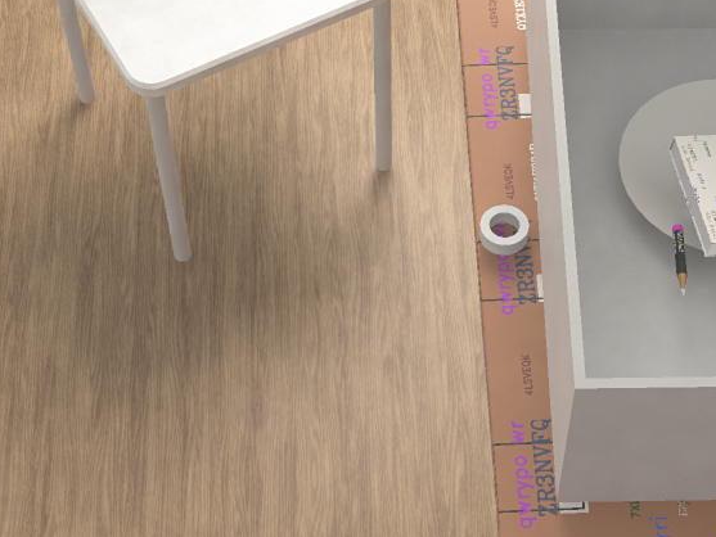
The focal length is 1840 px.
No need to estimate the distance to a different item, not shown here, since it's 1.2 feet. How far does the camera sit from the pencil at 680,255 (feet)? Roughly 6.1 feet.
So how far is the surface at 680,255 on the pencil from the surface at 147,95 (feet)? I'd say 3.5 feet.
